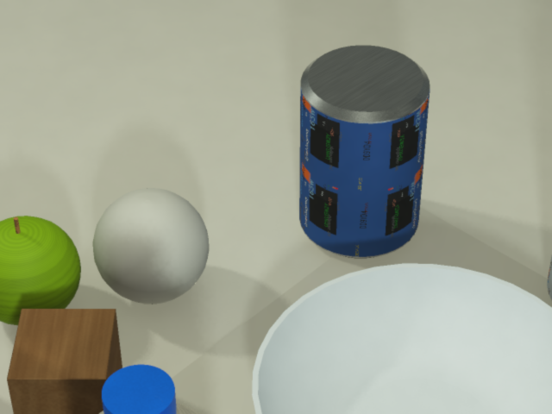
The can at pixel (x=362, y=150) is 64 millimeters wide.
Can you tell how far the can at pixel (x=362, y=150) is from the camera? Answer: 679 millimeters.
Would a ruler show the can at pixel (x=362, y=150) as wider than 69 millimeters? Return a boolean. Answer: False
